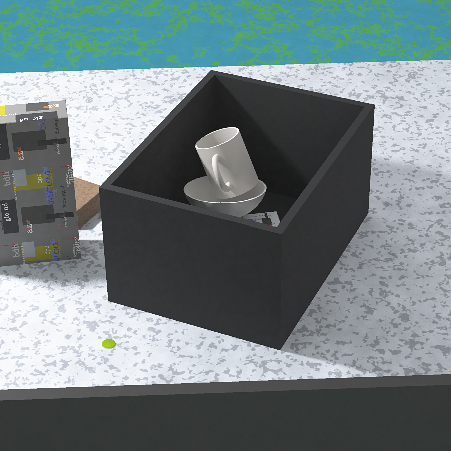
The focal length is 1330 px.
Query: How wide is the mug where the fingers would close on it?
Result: 0.07 metres
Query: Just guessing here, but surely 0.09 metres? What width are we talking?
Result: 0.07 metres
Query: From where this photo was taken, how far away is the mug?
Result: 2.16 metres
